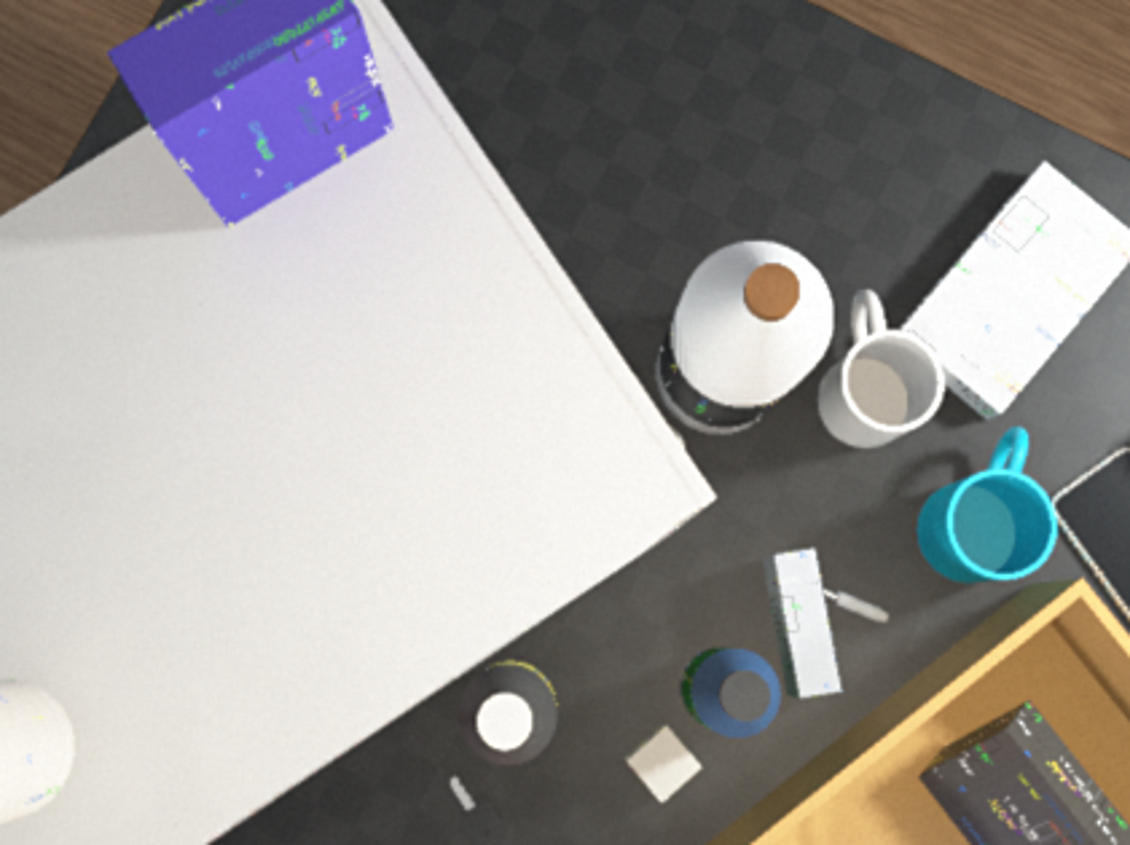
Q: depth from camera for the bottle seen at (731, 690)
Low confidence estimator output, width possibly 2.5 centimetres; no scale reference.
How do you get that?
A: Actual span ≈ 5.3 cm
Opposite edges: (711, 729), (749, 652)
Apparent span = √((749 - 711)² + (729 - 652)²) = 86 px
Focal length ≈ 1800 px
Distance = focal length · actual span / apparent span = 1800 · 5.3 / 86 = 110.9 cm
